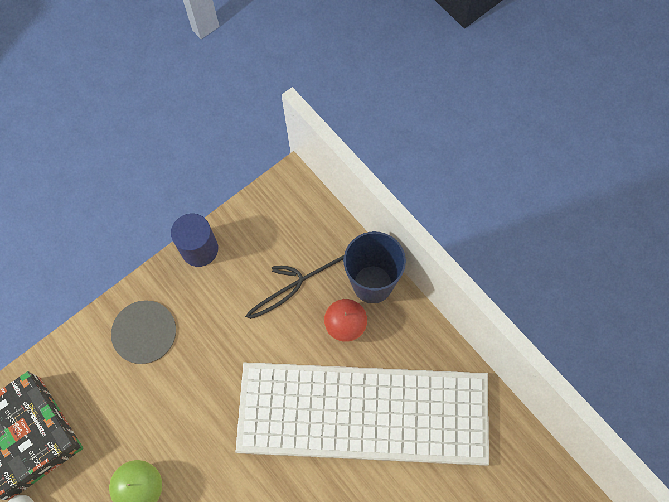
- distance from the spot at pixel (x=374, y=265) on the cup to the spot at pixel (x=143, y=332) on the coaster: 0.36 m.
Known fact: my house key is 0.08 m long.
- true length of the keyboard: 0.36 m.
